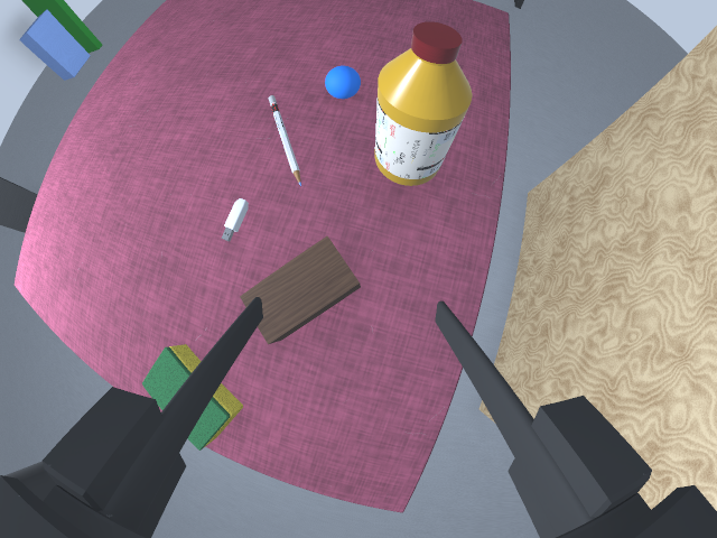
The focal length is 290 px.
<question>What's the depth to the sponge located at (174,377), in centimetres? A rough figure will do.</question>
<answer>22 cm</answer>
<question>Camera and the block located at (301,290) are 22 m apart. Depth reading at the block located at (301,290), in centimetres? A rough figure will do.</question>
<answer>Roughly 22 cm. The 22 m figure must have the wrong number or unit.</answer>
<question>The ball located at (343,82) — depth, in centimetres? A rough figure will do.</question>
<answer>26 cm</answer>
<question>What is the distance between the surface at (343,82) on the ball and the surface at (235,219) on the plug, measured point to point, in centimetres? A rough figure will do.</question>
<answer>18 cm</answer>
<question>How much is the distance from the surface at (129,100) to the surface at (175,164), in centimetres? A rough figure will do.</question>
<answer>22 cm</answer>
